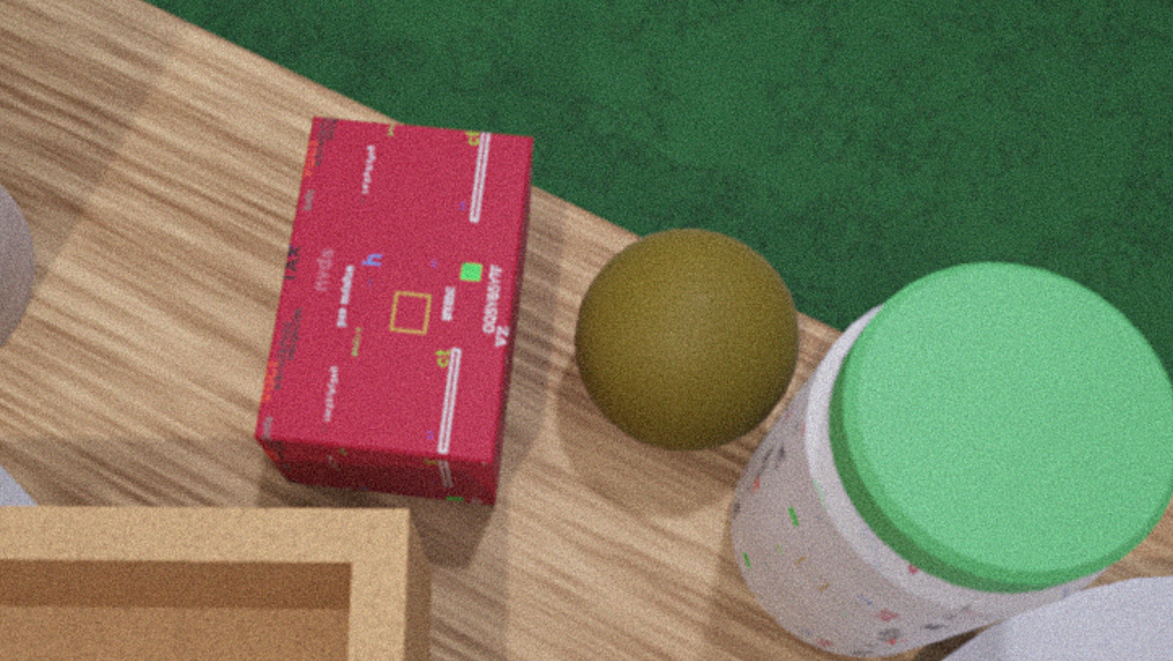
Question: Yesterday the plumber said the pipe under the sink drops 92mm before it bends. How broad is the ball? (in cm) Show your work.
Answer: Distance from the camera ≈ 29.2 cm
Endpoints: (575, 340), (799, 340)
Apparent size = 799 - 575 = 224 px
Focal length ≈ 1200 px
Actual size = distance from the camera · apparent size / focal length = 29.2 · 224 / 1200 = 5.5 cm
